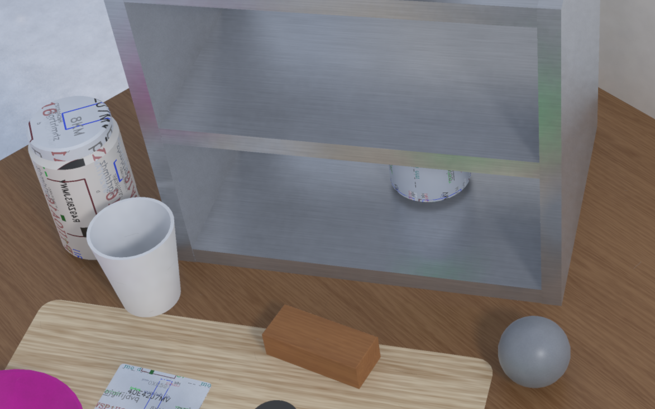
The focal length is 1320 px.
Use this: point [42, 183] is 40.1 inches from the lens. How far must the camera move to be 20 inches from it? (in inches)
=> 20.1 inches
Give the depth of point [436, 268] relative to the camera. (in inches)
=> 39 inches
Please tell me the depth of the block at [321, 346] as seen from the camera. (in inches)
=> 36.9 inches
